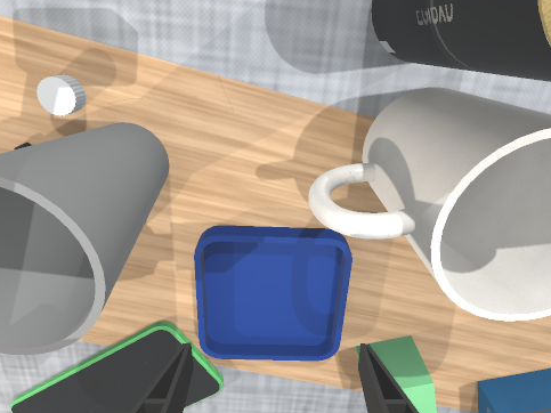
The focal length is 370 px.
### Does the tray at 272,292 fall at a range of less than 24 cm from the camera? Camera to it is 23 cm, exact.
yes

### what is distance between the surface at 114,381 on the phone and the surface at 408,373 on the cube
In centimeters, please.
20 cm

